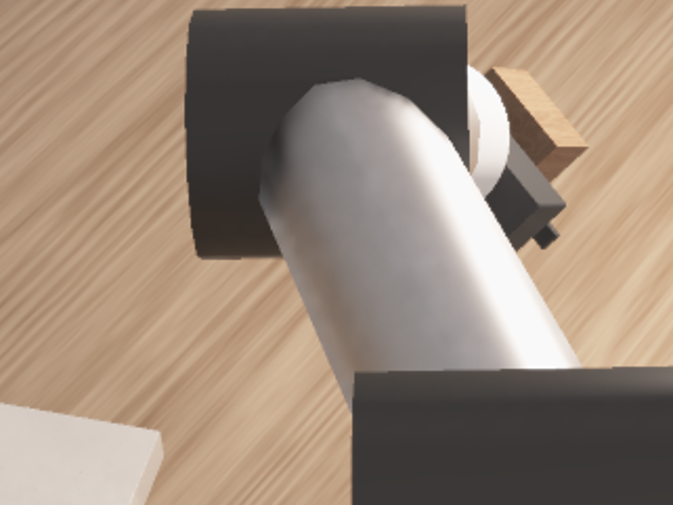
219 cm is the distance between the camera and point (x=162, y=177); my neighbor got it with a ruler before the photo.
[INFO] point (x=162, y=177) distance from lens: 219 cm
